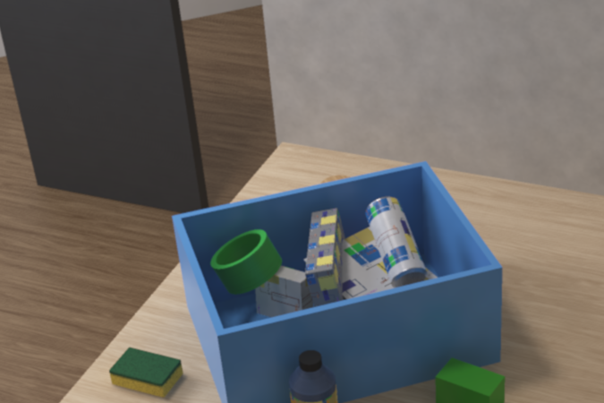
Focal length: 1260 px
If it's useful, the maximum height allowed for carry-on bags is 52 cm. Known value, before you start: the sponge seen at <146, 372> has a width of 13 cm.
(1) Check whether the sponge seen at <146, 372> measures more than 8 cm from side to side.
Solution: Yes.
